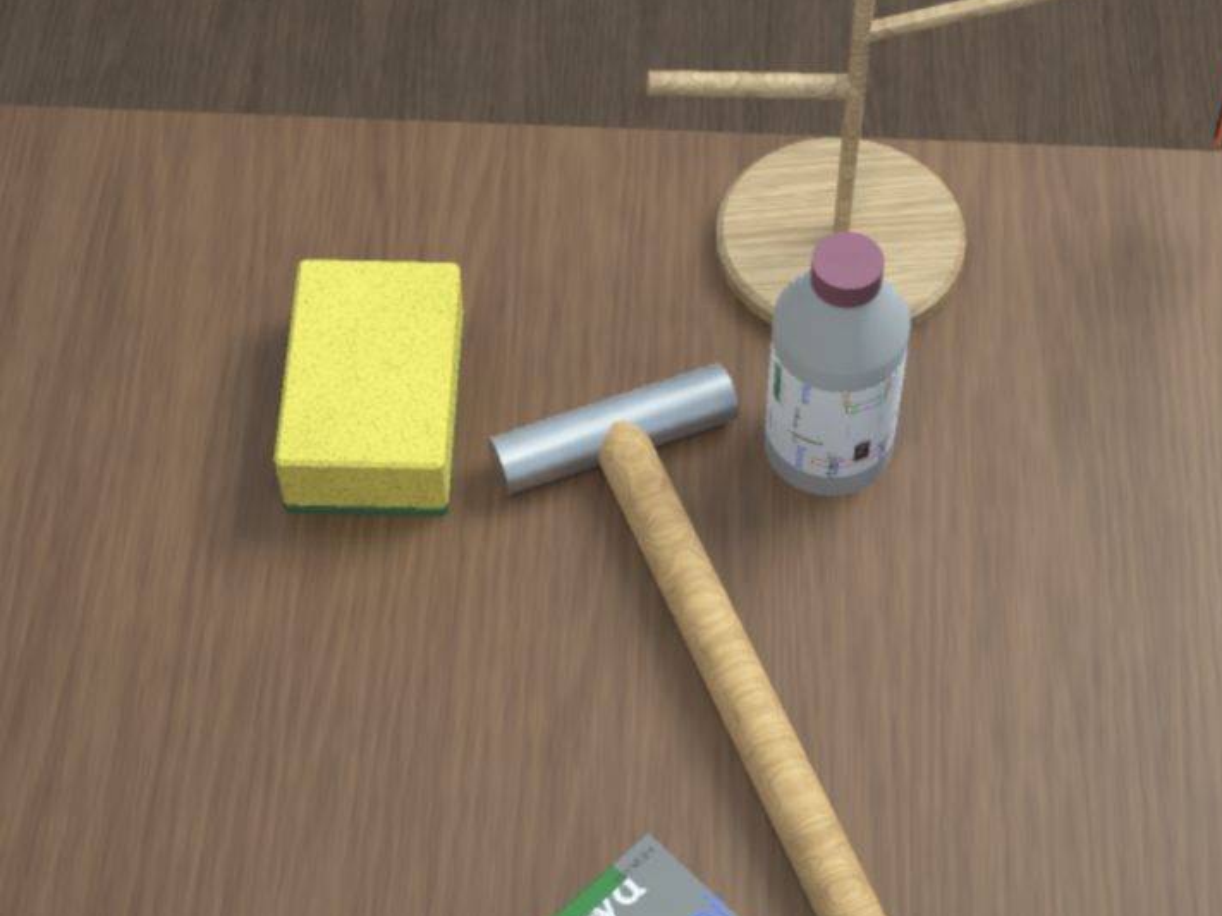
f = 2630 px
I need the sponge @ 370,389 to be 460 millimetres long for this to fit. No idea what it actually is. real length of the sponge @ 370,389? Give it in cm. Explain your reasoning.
Distance from the camera ~ 117.3 cm
Endpoints: (359, 514), (379, 261)
Size in the image = sqrt((379 - 359)**2 + (514 - 261)**2) = 254 px
Physical size = distance from the camera * size in the image / focal length = 117.3 * 254 / 2630 = 11.3 cm
